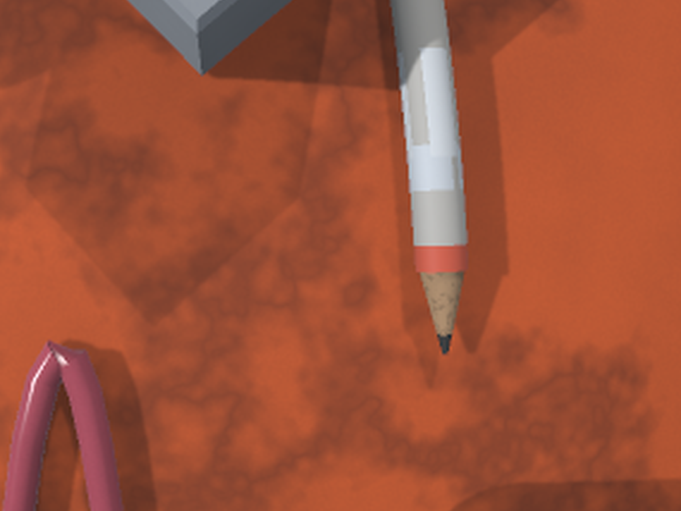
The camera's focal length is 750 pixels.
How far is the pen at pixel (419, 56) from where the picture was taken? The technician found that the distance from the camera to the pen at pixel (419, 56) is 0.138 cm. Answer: It looks closer to 0.138 m, so I'd double-check that 0.138 cm.
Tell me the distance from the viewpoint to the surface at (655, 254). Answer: 0.159 m
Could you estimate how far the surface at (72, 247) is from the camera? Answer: 0.139 m
